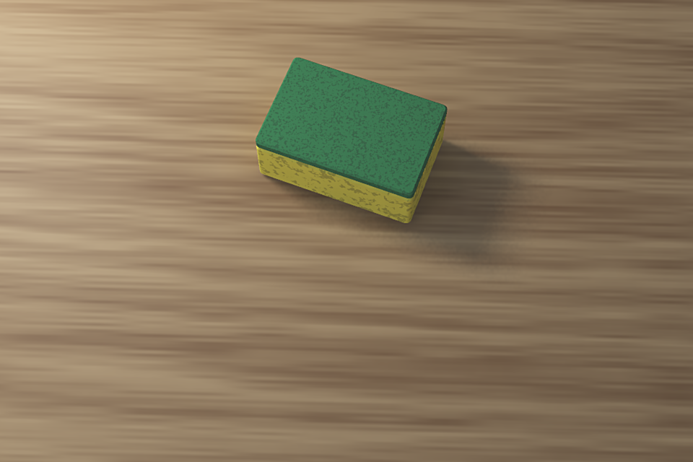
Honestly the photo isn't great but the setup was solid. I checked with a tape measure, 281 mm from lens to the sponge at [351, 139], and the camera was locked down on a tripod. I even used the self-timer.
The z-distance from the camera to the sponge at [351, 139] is 281 mm.
